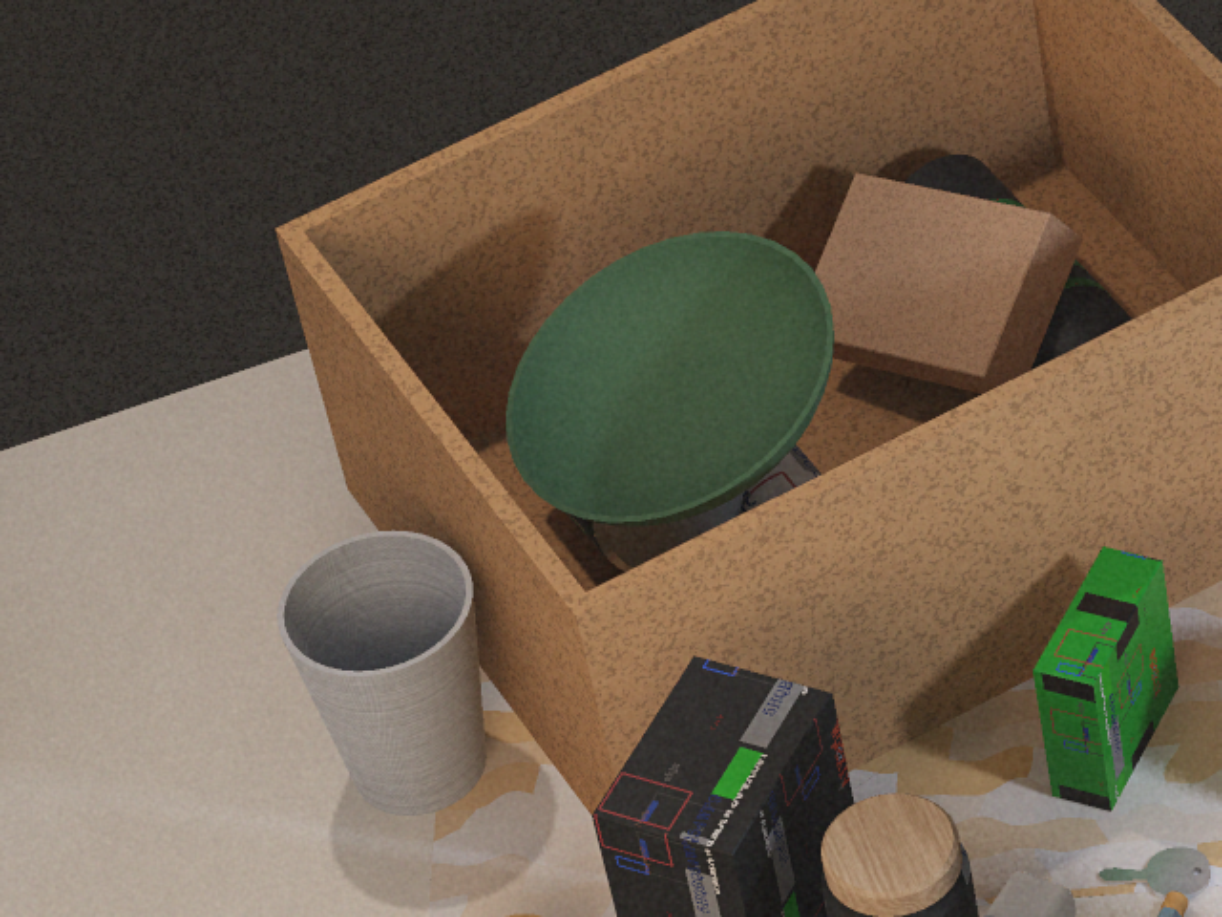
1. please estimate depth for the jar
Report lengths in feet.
7 feet
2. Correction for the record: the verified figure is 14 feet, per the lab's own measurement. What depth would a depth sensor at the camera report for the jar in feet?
14 feet
